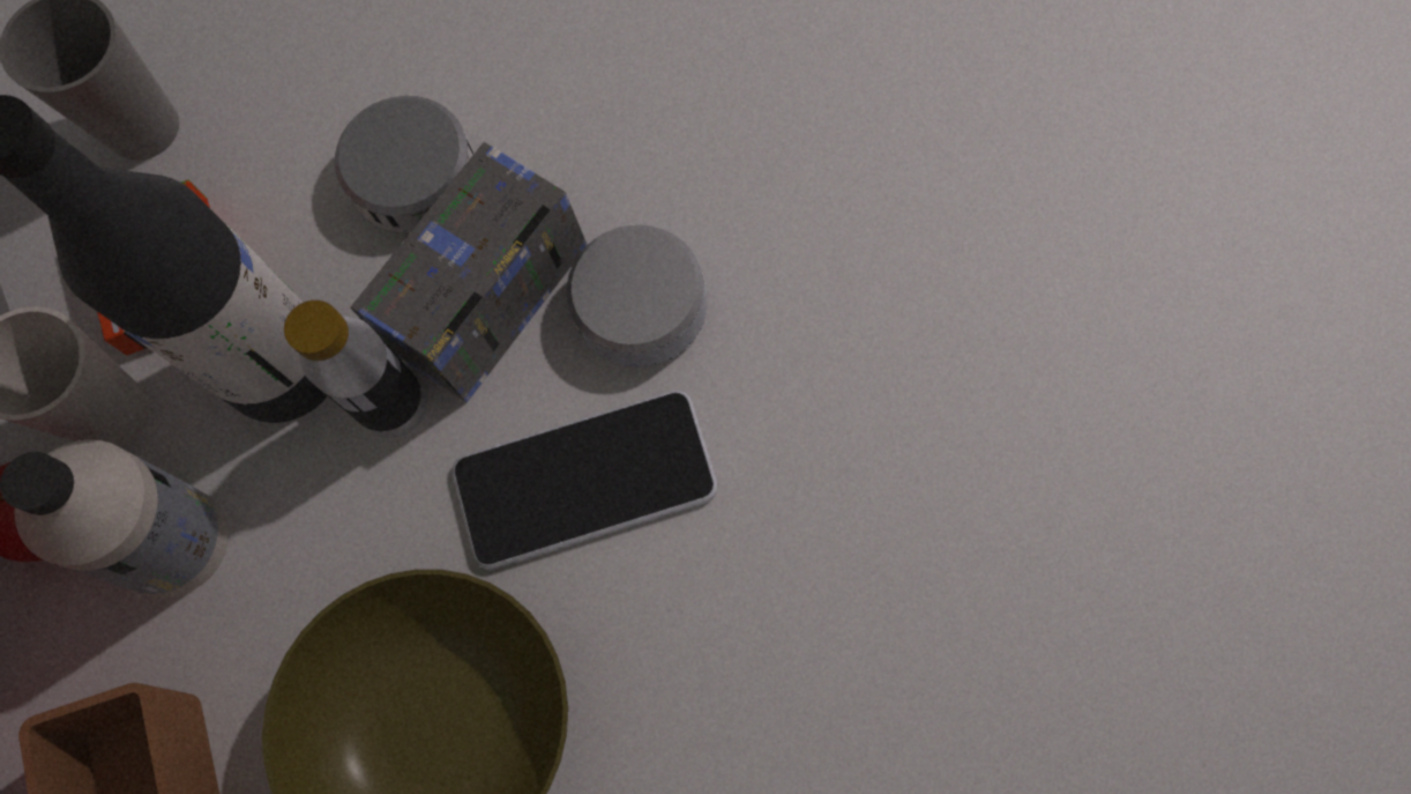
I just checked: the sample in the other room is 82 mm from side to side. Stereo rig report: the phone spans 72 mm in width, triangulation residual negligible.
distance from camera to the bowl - 769 mm.
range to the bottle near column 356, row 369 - 727 mm.
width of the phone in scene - 72 mm.
